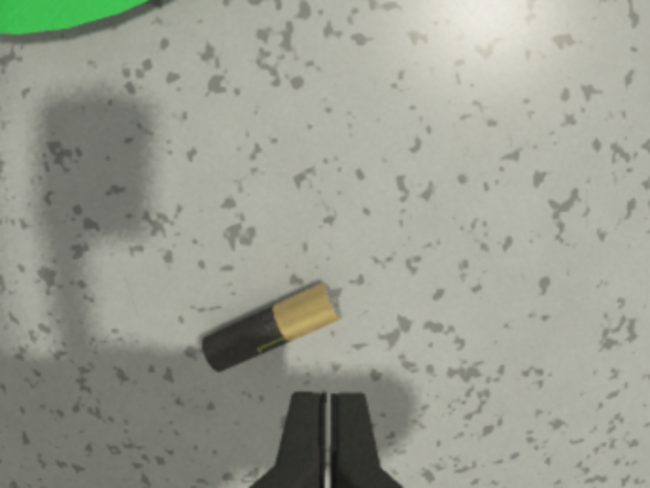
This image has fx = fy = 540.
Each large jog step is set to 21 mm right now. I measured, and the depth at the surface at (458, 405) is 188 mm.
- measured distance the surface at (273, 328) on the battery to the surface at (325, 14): 95 mm.
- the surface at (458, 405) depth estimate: 188 mm.
